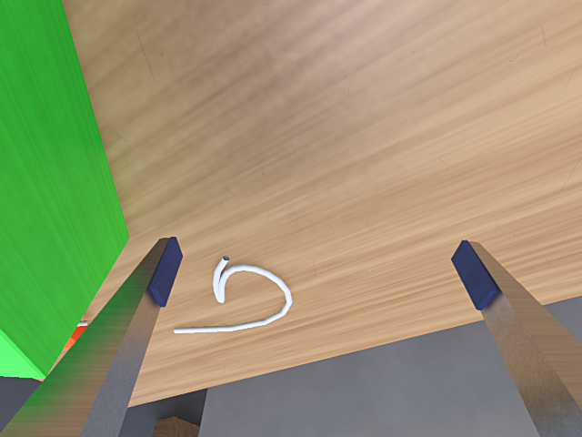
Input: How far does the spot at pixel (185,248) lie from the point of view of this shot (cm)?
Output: 21.2 cm
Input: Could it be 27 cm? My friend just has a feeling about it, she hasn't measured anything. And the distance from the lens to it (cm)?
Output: 21.2 cm
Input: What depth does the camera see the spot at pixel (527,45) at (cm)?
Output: 12.9 cm
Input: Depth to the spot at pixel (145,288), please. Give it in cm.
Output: 7.5 cm
